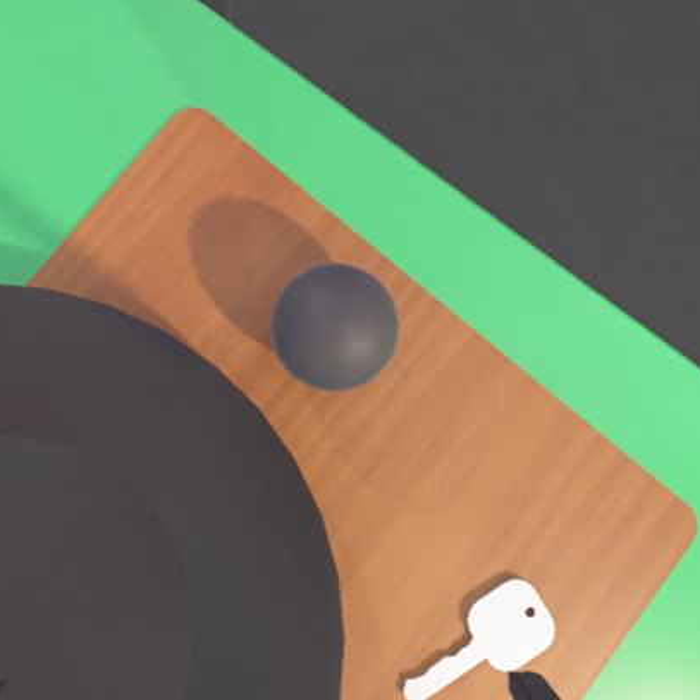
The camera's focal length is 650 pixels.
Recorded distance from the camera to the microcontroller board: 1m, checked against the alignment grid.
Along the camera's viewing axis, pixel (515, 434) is 0.228m out.
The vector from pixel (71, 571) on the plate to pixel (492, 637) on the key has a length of 0.14m.
